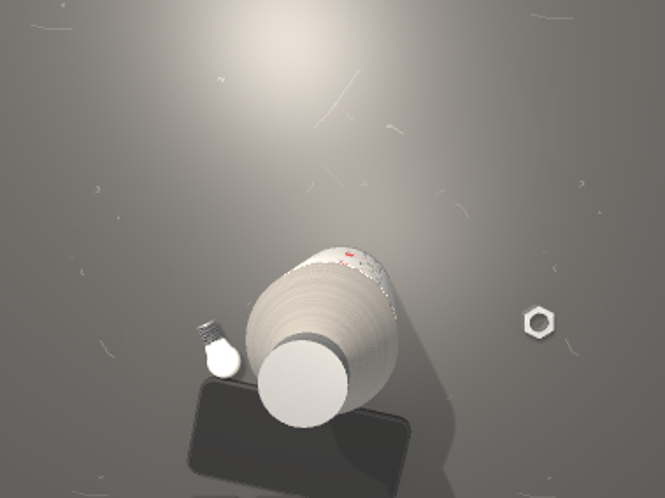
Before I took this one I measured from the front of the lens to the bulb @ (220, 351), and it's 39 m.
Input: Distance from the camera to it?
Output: I think there's been a mix-up: it looks like 39.4 cm, not 39 m.
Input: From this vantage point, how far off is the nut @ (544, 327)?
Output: 38.9 cm
